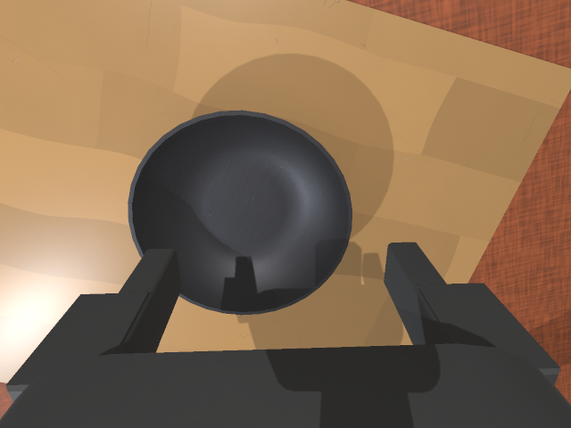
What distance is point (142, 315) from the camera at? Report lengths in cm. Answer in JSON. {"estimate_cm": 11.2}
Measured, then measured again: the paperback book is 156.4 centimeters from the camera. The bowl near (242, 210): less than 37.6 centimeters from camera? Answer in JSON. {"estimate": true}
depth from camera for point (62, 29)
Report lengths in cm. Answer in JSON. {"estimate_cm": 24.2}
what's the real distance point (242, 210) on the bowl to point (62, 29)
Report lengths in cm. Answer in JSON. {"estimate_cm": 17.7}
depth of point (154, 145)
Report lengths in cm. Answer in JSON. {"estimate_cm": 23.8}
